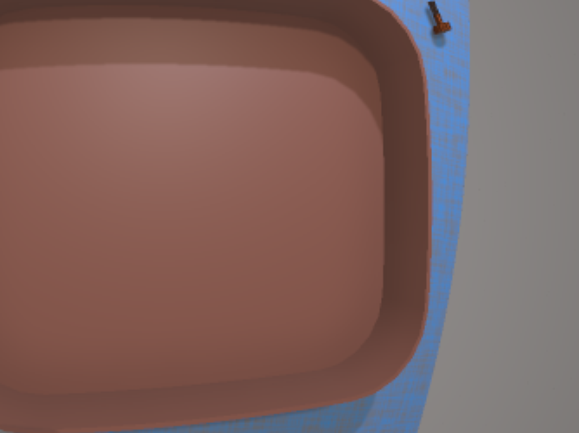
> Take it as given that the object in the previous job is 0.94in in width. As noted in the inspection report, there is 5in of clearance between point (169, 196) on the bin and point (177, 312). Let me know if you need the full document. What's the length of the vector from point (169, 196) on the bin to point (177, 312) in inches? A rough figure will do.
5
